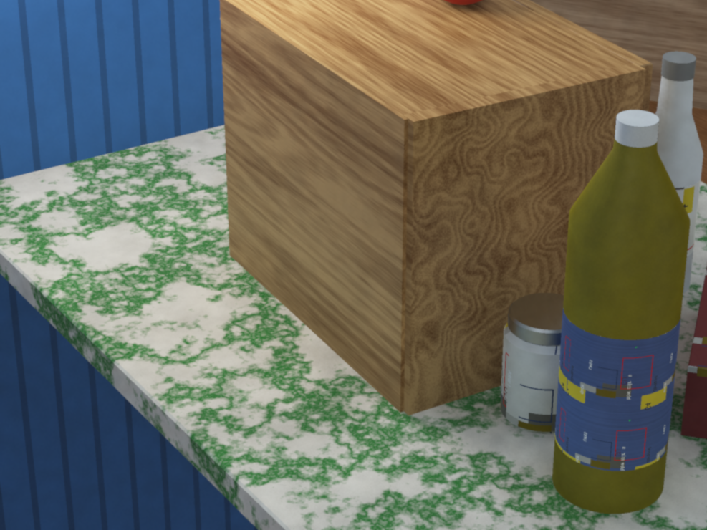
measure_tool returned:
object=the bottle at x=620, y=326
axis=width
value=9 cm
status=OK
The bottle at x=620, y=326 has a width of 9 cm.
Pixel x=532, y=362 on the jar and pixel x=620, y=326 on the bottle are 16 cm apart.
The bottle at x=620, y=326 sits 128 cm from the camera.
